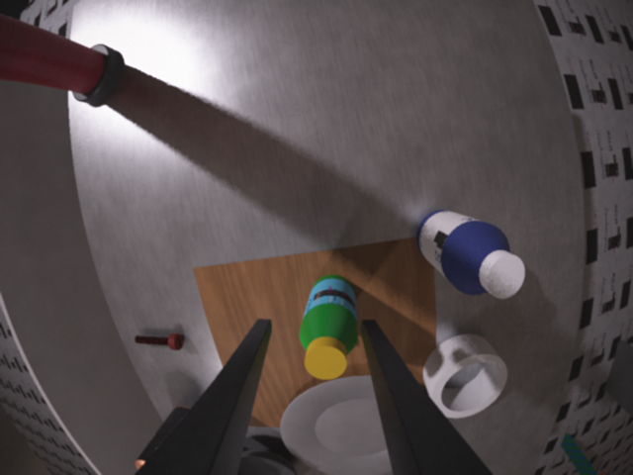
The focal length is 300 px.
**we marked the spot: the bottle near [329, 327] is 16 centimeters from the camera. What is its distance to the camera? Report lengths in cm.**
16 centimetres

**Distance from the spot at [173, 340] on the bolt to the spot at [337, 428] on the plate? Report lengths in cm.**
19.1 centimetres

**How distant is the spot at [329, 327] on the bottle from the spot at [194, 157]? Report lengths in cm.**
17.7 centimetres

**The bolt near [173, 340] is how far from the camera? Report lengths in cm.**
25 centimetres

